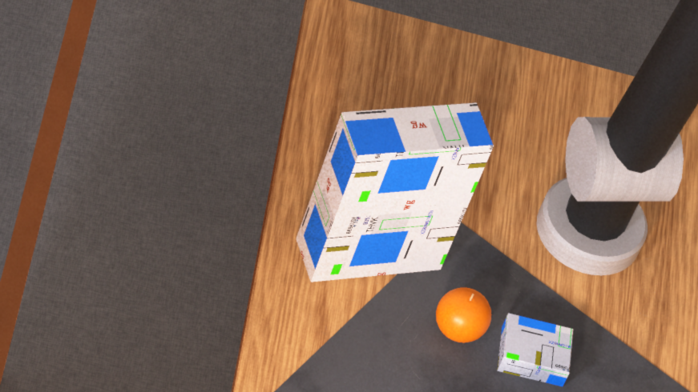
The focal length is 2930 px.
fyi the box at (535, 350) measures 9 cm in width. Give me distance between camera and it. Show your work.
Physical size ≈ 9.0 cm (your figure)
Opposite edges: (500, 341), (570, 358)
Apparent size = √((570 - 500)² + (358 - 341)²) = 72 px
Distance from the camera = focal length × physical size / apparent size = 2930 × 9.0 / 72 = 366.2 cm
